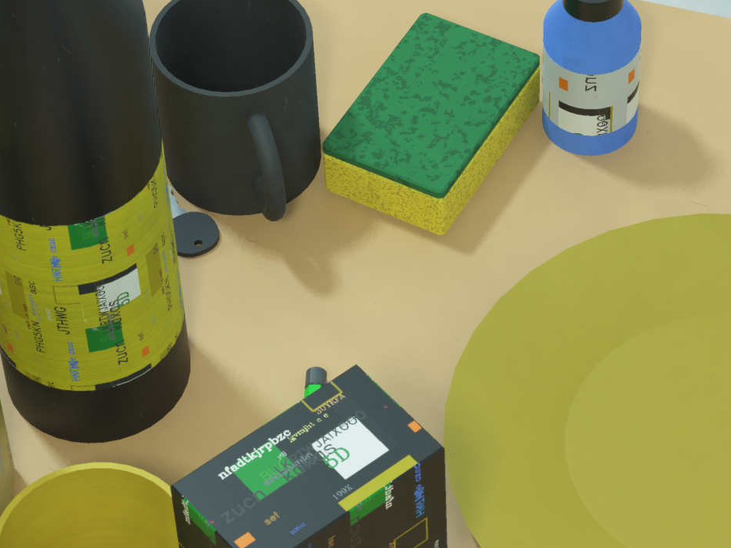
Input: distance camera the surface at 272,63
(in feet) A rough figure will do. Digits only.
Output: 5
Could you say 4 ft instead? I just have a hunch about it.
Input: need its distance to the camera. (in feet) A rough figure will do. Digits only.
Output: 5
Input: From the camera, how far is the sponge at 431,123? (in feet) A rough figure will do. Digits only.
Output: 5
